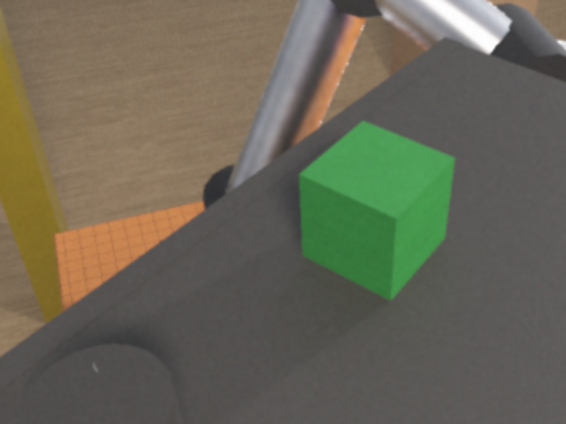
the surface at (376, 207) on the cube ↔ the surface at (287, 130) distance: 39.4 centimetres
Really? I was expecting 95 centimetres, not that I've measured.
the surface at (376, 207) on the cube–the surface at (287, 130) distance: 39.4 centimetres
